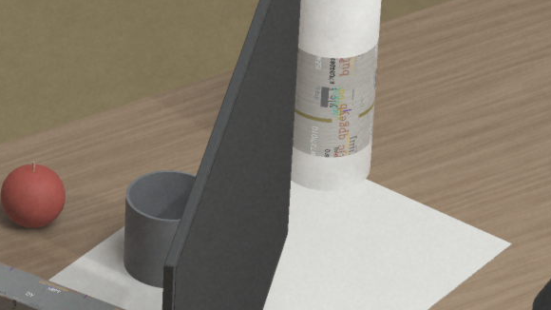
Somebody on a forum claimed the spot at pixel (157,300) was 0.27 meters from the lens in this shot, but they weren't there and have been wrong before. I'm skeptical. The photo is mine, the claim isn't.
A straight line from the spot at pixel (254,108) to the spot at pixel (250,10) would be 2.24 meters long.
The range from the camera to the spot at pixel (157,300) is 4.87 meters.
